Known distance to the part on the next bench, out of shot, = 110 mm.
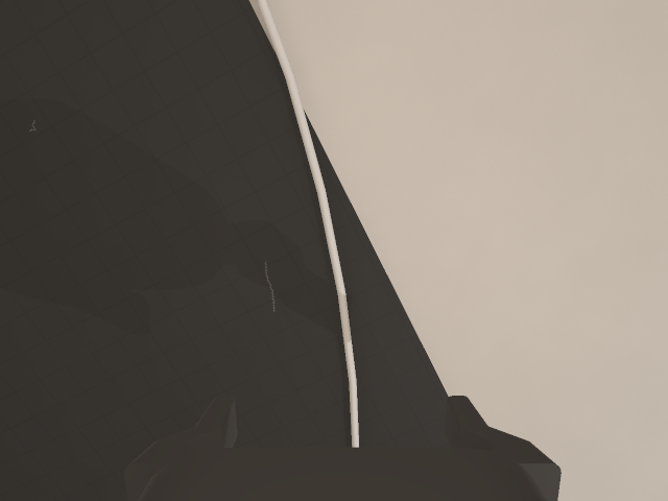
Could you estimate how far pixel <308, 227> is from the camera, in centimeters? about 19.3 centimeters
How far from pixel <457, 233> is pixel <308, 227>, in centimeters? about 7.3 centimeters
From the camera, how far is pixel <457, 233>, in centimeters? about 19.4 centimeters
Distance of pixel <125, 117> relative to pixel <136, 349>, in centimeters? about 11.7 centimeters
